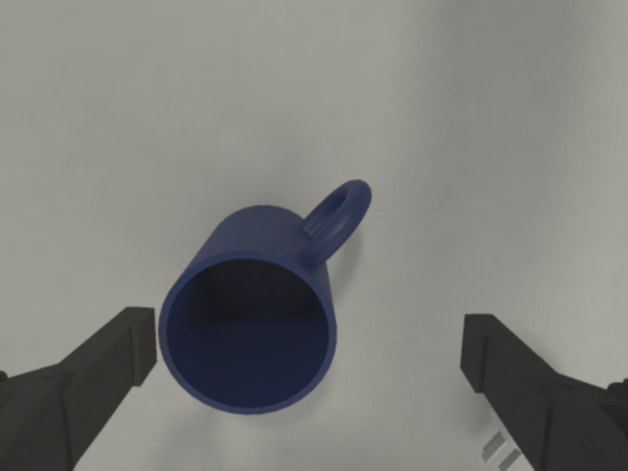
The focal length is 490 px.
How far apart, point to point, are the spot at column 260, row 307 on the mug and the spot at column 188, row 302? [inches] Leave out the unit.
2.3
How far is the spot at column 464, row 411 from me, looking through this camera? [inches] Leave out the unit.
11.4
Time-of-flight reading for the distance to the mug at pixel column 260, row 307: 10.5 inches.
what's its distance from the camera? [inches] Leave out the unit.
10.5
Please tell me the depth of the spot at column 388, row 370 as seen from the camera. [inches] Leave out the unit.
11.1
